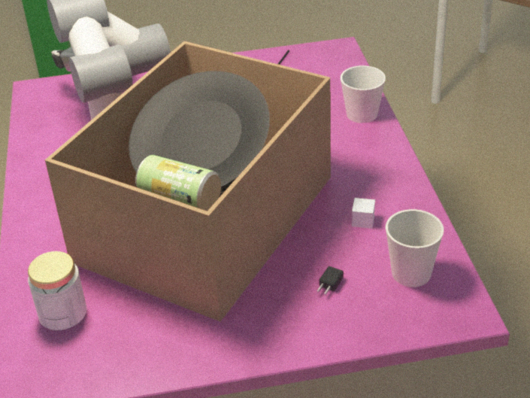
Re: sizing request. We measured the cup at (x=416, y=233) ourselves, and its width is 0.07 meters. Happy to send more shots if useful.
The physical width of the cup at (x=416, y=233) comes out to 0.07 meters.
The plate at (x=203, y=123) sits 1.35 meters from the camera.
